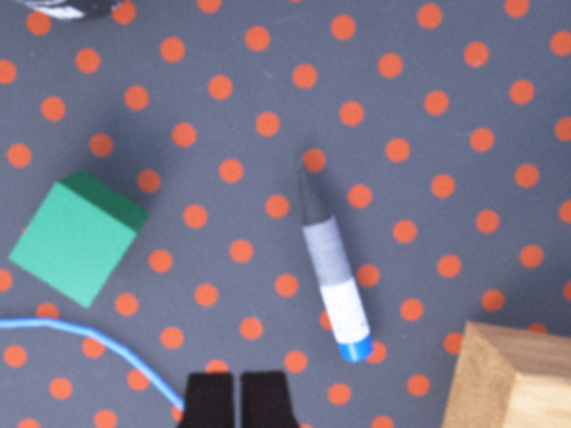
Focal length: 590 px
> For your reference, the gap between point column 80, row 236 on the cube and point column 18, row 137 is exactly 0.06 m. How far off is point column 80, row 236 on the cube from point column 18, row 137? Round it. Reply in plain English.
Straight line: 0.06 m.
